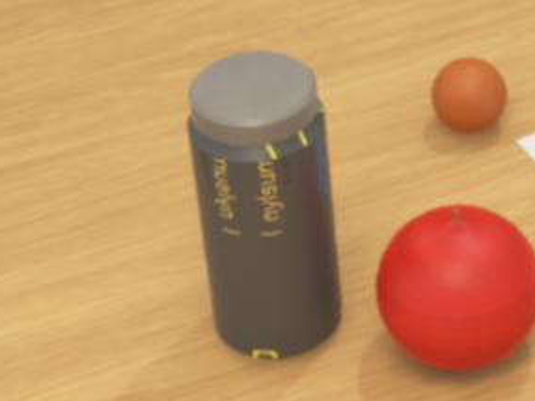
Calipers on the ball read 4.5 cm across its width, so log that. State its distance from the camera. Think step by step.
Physical size ≈ 4.5 cm (given)
Edges: (431, 96), (506, 96)
Size in pixels = 506 − 431 = 75 px
Focal length ≈ 2130 px
Depth = focal length × physical size / size in pixels = 2130 × 4.5 / 75 = 127.8 cm
